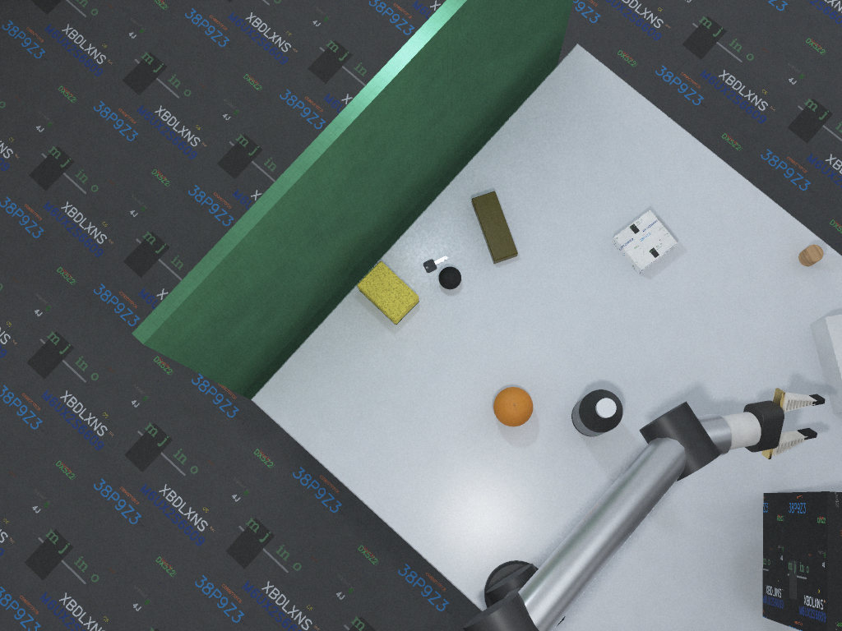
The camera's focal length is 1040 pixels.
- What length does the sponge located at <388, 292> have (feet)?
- 0.3 feet
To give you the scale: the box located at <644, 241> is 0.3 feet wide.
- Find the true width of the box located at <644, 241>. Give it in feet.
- 0.3 feet
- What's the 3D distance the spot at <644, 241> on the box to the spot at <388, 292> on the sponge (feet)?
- 1.6 feet
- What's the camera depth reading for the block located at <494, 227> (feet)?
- 6.3 feet
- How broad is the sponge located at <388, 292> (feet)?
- 0.2 feet
